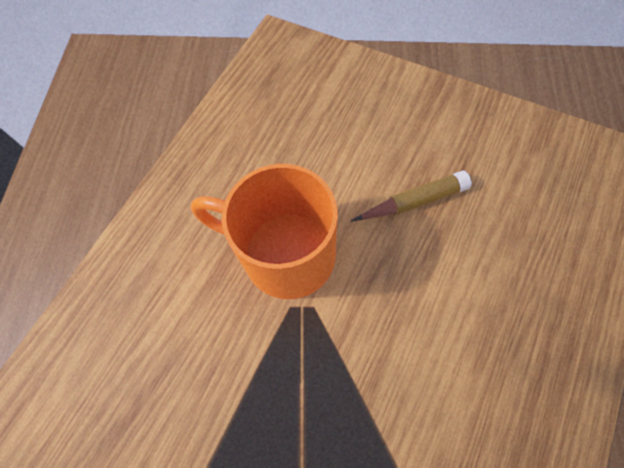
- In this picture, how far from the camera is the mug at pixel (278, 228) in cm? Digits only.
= 36
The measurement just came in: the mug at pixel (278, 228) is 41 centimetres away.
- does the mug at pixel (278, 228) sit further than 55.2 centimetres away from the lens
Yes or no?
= no
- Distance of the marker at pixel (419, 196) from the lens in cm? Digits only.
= 40.2
